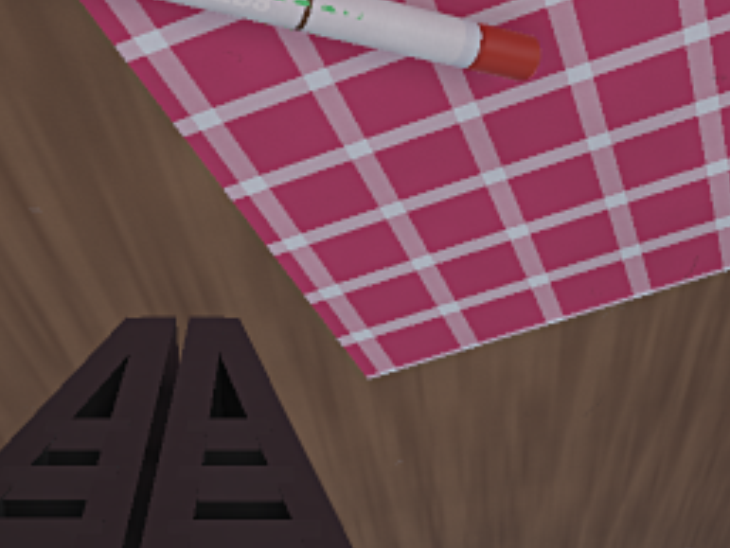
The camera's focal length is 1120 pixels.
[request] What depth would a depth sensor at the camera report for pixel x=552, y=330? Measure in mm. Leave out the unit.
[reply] 318
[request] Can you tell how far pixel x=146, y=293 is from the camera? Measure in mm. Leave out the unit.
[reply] 272
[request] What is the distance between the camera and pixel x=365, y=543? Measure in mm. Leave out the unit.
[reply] 427
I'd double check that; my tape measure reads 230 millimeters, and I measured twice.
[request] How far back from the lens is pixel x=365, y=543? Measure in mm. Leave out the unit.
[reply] 230
